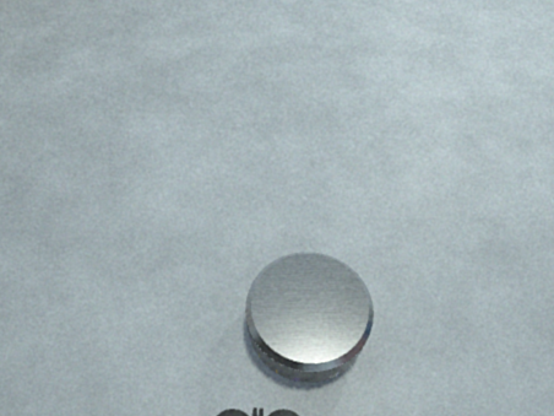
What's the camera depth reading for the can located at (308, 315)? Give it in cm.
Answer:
24.2
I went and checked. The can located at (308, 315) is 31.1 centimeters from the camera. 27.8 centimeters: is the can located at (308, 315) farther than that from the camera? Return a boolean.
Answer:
true
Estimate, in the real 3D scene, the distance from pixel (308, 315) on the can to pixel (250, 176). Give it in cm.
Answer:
21.1
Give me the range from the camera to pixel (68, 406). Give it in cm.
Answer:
31
